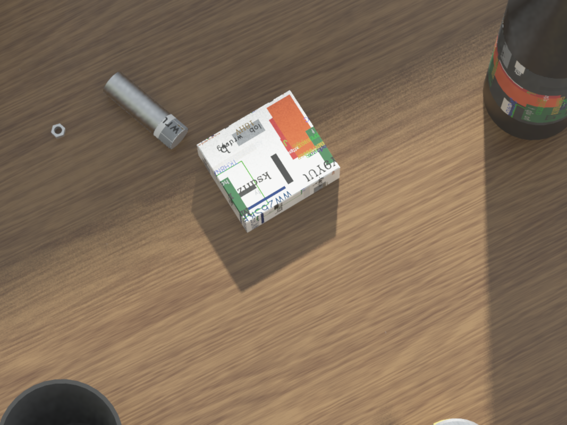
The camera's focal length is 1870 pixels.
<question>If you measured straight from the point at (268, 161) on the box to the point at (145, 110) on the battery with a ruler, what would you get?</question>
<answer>roughly 0.1 m</answer>
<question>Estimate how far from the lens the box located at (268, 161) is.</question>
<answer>roughly 1.41 m</answer>
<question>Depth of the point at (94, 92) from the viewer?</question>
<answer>roughly 1.45 m</answer>
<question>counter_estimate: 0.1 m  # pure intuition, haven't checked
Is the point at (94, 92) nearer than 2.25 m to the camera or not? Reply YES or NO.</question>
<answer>YES</answer>
